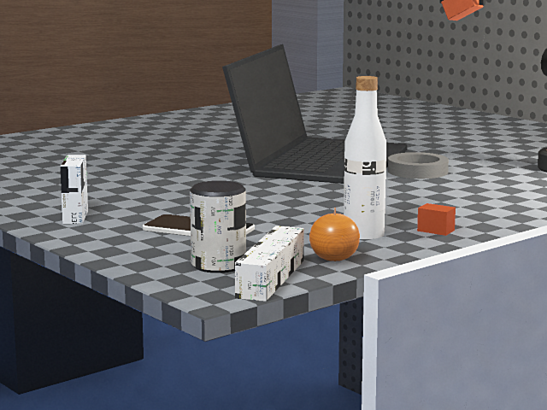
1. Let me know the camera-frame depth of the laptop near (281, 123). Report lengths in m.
2.33
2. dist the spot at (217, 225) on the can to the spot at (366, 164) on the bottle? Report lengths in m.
0.27
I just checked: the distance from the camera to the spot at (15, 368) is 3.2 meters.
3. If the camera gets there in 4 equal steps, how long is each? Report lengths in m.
0.8
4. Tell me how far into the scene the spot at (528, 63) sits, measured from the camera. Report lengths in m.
2.62
